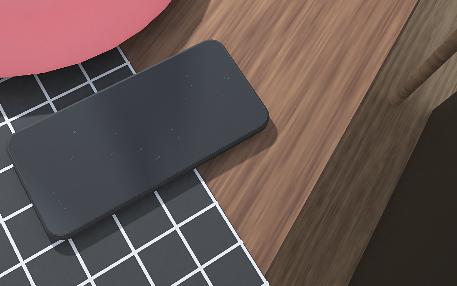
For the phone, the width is 7.2 cm.
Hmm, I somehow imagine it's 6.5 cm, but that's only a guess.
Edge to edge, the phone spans 7.2 cm.
